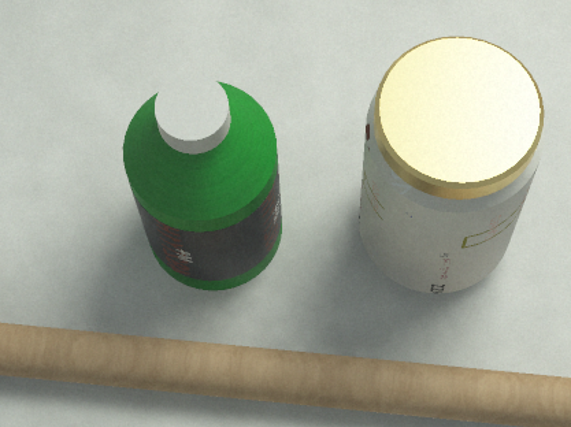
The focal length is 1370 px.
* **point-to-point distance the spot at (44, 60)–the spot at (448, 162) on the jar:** 26.1 centimetres
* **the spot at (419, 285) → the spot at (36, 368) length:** 18.4 centimetres
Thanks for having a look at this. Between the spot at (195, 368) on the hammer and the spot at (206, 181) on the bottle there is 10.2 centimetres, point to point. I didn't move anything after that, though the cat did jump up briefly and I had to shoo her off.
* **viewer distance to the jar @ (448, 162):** 54.8 centimetres
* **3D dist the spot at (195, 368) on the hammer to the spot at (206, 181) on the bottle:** 10.2 centimetres
